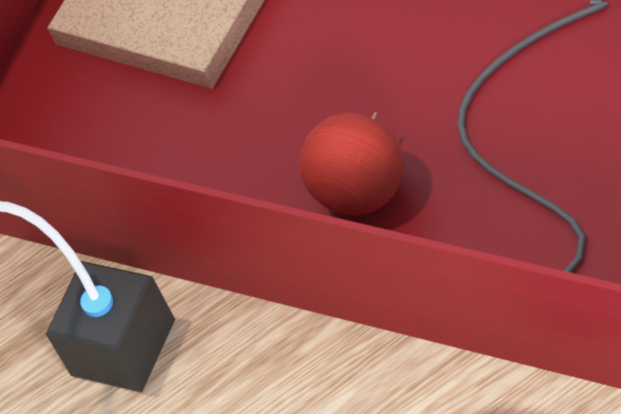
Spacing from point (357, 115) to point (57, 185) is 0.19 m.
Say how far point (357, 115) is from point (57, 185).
0.19 m.

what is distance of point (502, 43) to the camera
1.96 m.

